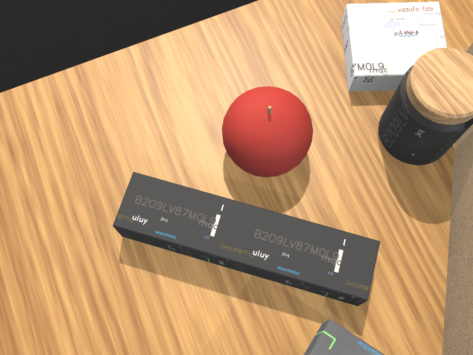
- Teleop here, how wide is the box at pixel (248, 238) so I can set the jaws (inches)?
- around 2.1in
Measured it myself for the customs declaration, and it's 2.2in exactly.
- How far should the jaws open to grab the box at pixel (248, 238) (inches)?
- 2.2in
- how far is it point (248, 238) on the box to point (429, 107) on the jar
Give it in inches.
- around 6.9in
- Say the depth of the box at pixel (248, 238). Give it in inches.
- around 17.3in
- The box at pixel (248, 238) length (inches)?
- around 8.4in
